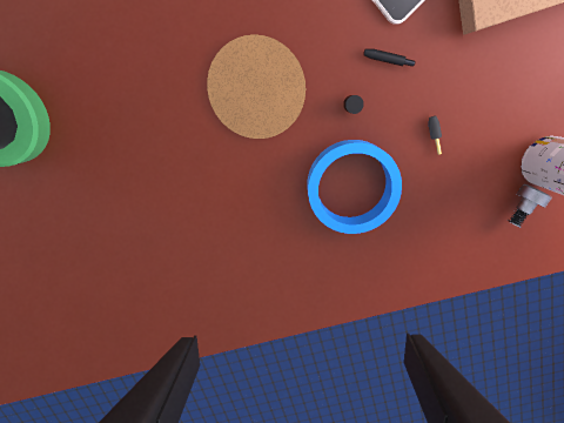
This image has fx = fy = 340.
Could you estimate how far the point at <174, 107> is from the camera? approx. 34.9 centimeters
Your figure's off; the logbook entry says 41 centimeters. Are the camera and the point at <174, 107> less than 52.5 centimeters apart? yep
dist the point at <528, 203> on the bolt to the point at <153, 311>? approx. 52.1 centimeters
